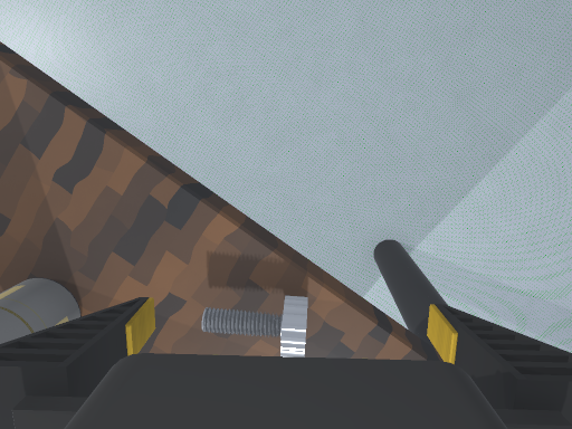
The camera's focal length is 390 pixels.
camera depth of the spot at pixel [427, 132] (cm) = 105.6
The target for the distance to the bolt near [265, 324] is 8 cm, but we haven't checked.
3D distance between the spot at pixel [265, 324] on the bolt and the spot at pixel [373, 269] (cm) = 95.6
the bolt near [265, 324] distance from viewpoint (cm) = 24.1
